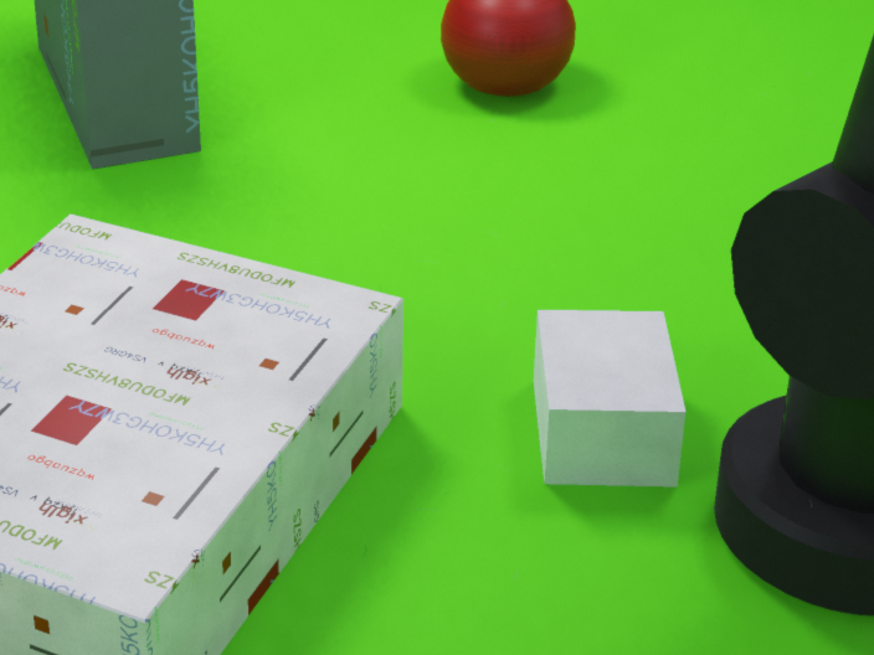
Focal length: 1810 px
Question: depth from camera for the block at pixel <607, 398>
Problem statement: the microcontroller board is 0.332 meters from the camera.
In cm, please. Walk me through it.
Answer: Actual span ≈ 6.0 cm
Edges: (536, 396), (682, 399)
Span in pixels = √((682 - 536)² + (399 - 396)²) = 146 px
Distance from the camera = focal length · actual span / span in pixels = 1810 · 6.0 / 146 = 74.4 cm
